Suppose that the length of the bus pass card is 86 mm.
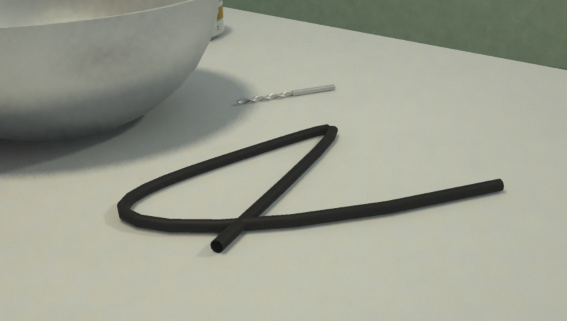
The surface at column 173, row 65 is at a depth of 337 mm.
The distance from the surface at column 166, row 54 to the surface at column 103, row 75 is 33 mm.
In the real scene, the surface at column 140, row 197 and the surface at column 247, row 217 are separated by 54 mm, point to point.
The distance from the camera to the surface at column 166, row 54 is 327 mm.
